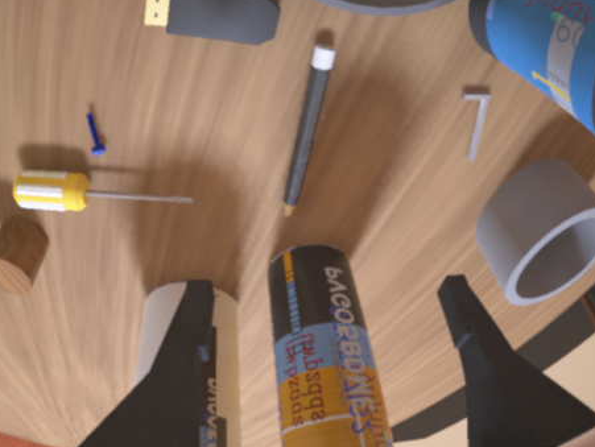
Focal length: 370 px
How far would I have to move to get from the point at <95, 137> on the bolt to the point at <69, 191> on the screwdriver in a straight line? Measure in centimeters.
3 cm
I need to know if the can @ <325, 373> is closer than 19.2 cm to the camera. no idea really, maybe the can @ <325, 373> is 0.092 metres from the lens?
yes
